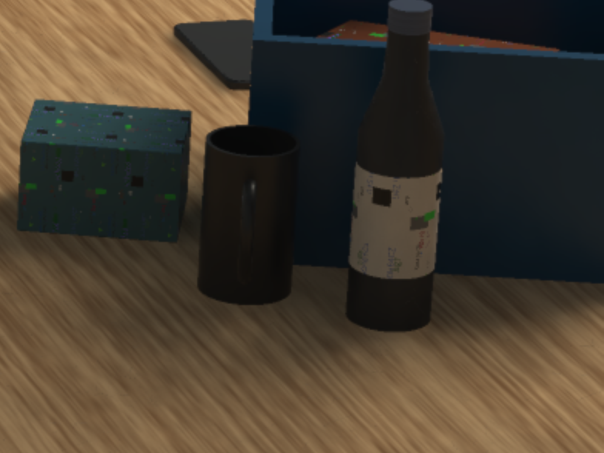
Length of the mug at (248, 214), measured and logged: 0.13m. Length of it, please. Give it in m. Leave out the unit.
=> 0.13
